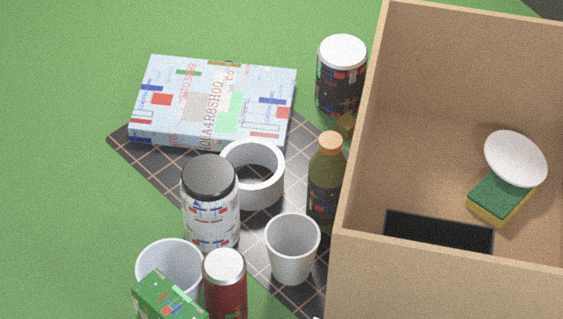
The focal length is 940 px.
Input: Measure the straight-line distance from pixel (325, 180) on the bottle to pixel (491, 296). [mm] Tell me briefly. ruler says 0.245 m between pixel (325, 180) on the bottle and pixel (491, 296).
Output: 245 mm, as you mentioned.
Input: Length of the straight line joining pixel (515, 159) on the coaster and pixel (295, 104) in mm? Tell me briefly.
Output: Straight line: 315 mm.
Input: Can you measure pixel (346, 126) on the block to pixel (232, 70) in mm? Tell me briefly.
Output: It comes to 187 mm.
